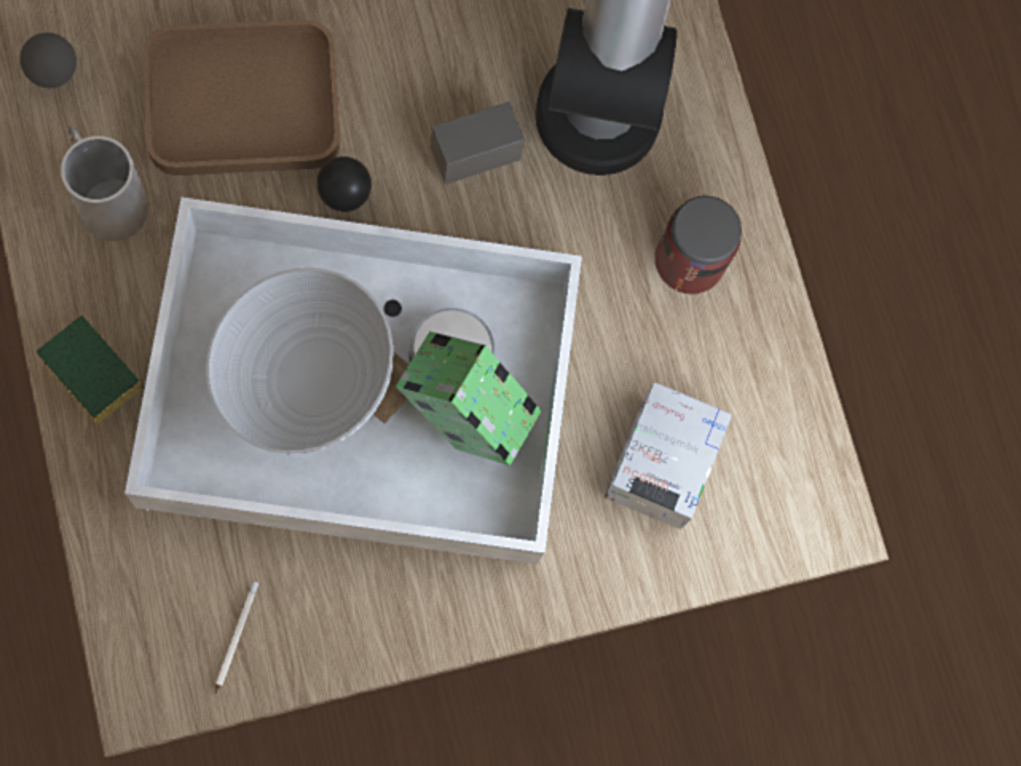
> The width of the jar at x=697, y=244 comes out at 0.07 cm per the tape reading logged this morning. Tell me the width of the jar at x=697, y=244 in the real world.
Roughly 0.07 m. The 0.07 cm figure must have the wrong number or unit.
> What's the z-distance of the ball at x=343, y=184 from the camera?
about 1.75 m
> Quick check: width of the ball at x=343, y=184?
about 0.05 m
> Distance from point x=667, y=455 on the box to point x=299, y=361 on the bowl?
about 0.37 m
